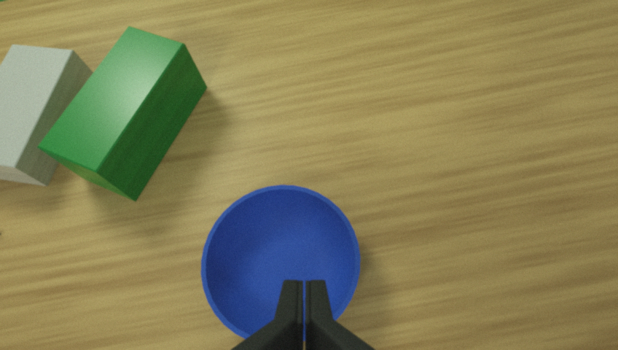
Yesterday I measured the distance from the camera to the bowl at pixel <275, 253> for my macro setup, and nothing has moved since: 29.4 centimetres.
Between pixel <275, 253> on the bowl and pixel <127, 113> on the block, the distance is 14.2 centimetres.
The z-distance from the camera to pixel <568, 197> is 29.6 centimetres.
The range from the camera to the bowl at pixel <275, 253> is 29.4 centimetres.
